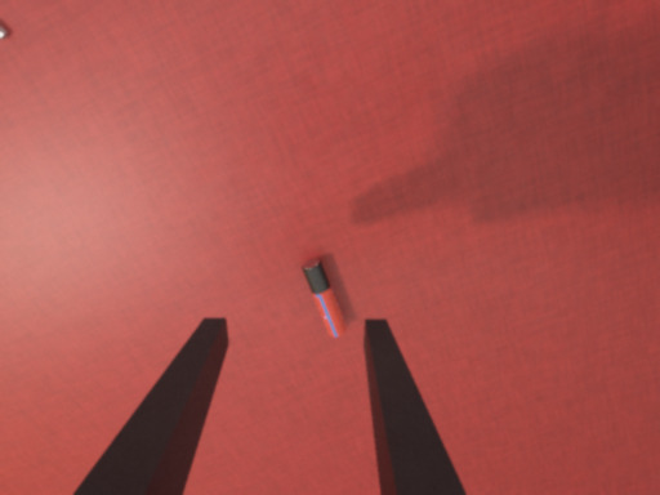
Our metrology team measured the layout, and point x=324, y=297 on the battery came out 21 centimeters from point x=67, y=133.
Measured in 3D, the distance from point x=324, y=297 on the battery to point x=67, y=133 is 21 centimeters.
